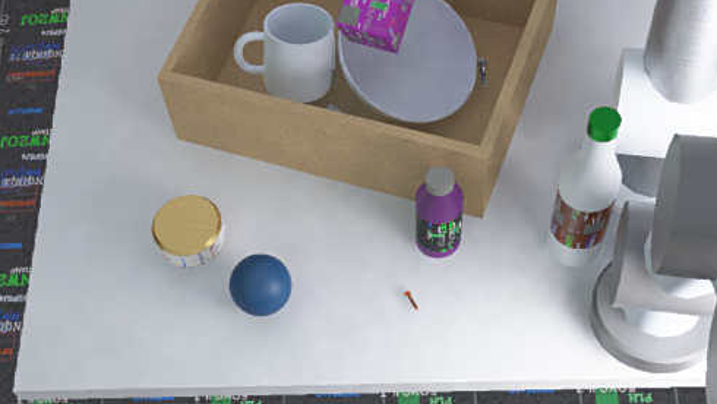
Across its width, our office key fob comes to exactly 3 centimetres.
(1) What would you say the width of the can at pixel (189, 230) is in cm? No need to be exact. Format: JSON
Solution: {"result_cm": 8}
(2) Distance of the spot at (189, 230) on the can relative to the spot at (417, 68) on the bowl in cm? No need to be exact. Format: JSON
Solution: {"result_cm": 36}
